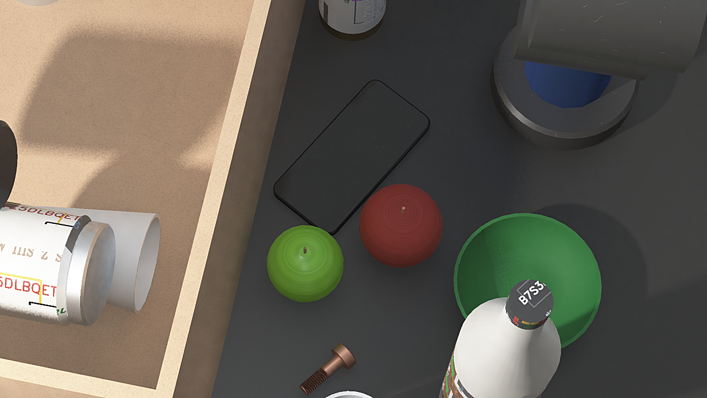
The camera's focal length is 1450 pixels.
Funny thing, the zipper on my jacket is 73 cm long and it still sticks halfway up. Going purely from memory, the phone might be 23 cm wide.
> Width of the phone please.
7.2 cm
